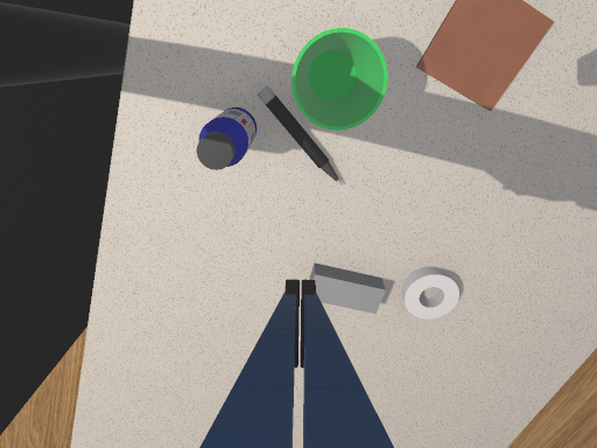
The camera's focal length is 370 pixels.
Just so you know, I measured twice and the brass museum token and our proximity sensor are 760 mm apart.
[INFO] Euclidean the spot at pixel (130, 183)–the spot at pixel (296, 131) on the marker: 210 mm
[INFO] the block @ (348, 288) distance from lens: 466 mm
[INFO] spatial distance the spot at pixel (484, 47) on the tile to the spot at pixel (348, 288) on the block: 301 mm
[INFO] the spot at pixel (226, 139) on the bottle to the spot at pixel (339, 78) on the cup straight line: 153 mm
